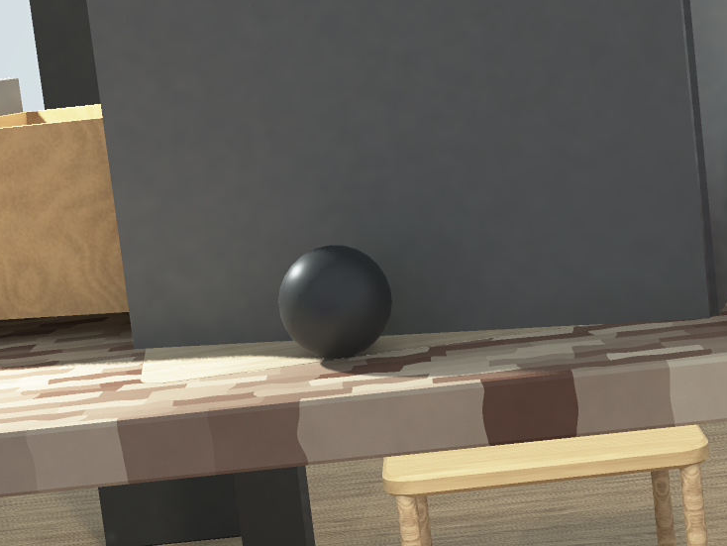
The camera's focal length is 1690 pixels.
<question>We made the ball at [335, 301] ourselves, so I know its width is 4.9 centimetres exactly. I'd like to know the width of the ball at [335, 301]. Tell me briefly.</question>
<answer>4.9 centimetres wide.</answer>
